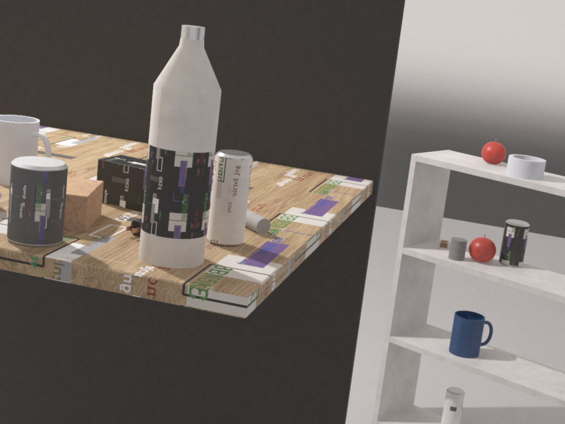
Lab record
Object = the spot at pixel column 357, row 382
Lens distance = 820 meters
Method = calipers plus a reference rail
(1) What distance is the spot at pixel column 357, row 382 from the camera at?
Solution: 820 meters can't be right. It looks like about 3.32 meters.
